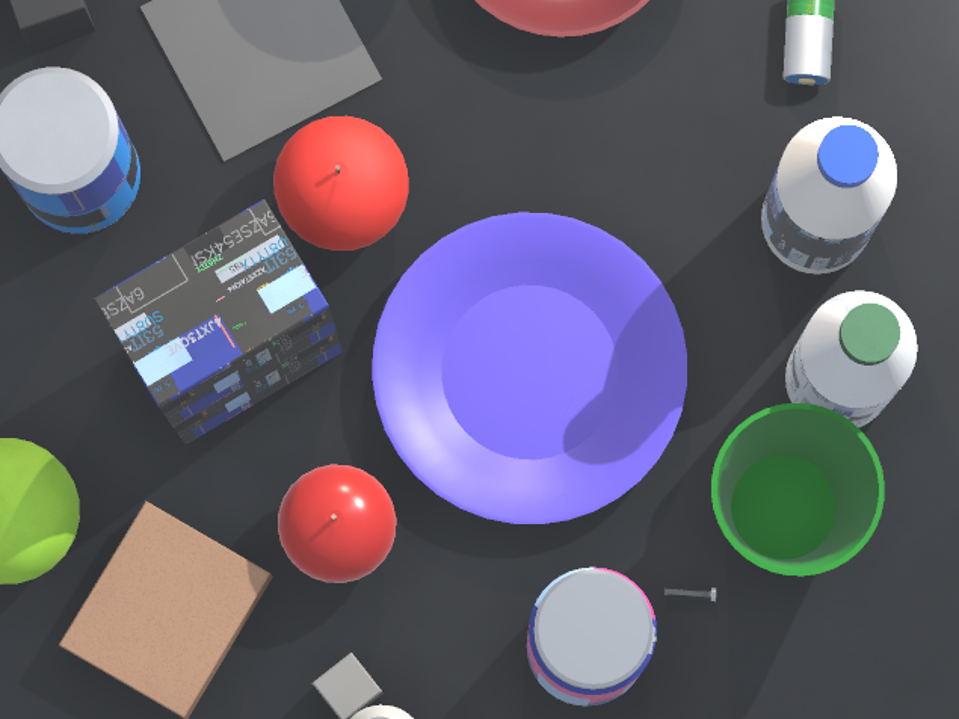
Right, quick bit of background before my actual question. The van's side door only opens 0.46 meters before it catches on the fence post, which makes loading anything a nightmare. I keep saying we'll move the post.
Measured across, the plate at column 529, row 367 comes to 0.17 meters.
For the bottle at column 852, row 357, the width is 0.06 meters.
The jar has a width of 0.06 meters.
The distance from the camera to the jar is 1.77 meters.
